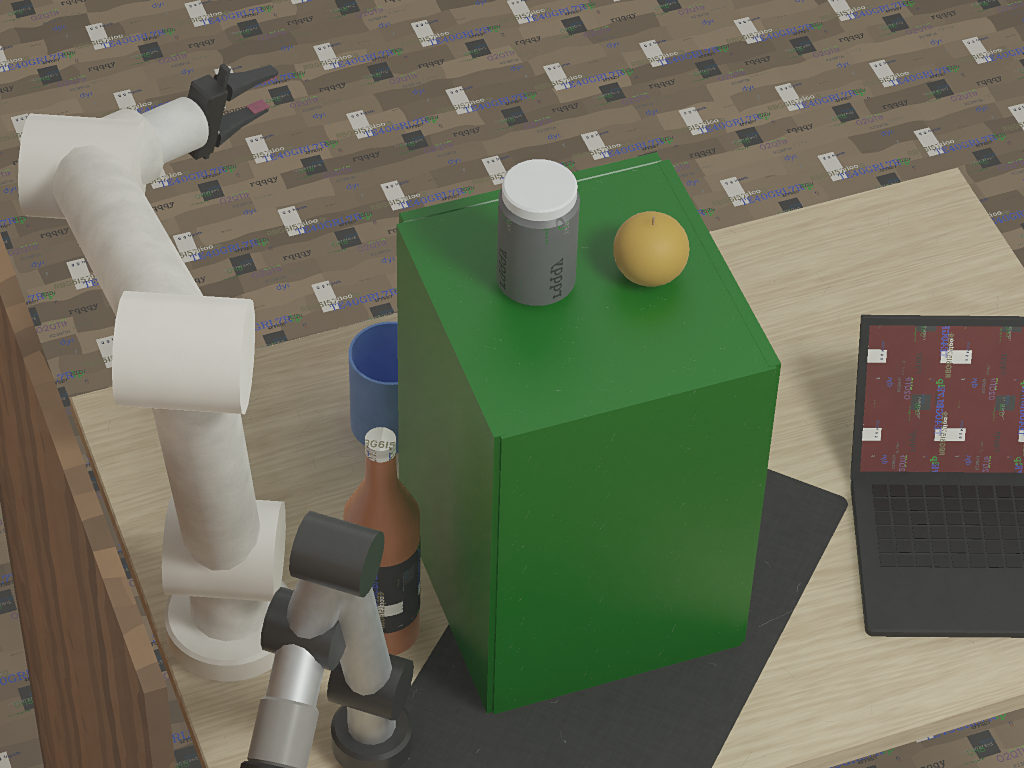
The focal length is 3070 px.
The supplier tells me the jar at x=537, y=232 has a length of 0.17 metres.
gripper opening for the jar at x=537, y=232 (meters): 0.09
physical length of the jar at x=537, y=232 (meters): 0.17
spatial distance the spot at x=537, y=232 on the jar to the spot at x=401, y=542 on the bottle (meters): 0.46
